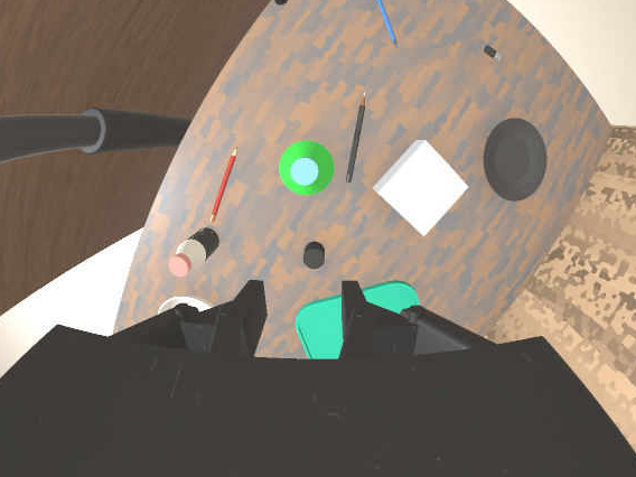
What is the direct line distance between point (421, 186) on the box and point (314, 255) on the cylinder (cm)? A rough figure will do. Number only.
20
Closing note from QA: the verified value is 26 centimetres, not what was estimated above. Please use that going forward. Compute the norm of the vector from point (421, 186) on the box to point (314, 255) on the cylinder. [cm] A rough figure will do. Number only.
26
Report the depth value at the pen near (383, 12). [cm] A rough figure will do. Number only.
50
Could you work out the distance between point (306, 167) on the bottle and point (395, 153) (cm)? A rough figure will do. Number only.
27
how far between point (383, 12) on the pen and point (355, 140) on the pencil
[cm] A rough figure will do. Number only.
30
